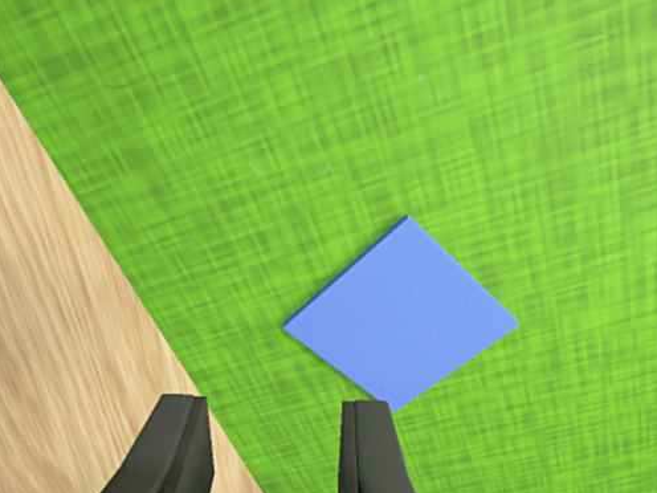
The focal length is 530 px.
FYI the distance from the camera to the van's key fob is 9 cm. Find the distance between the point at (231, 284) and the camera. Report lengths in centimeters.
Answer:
20.6 cm
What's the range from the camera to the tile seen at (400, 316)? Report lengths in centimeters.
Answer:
20.8 cm
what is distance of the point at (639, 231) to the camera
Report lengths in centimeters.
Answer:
19.6 cm
